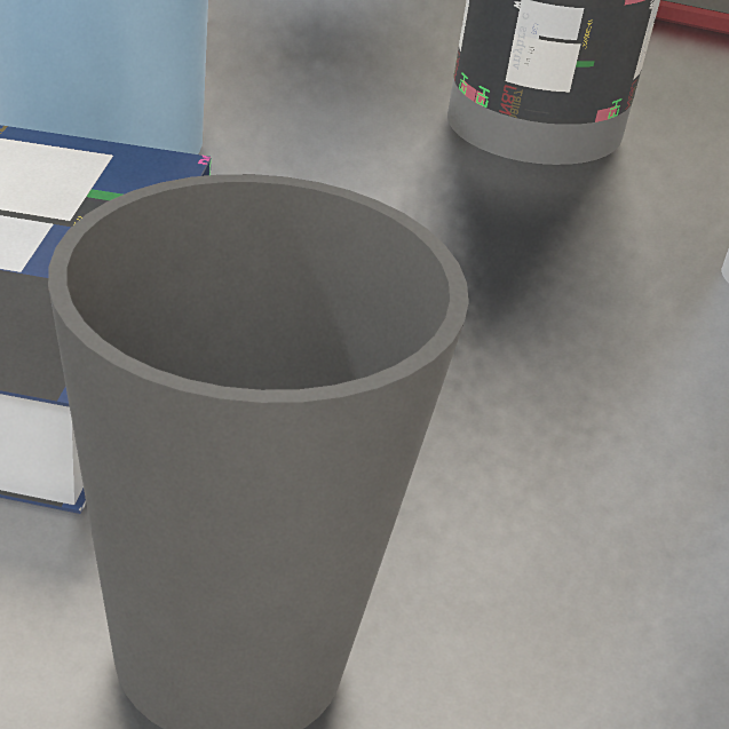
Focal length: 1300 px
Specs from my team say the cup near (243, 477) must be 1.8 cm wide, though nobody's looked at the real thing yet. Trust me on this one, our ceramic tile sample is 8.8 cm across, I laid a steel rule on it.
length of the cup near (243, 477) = 10.5 cm
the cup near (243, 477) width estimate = 5.9 cm
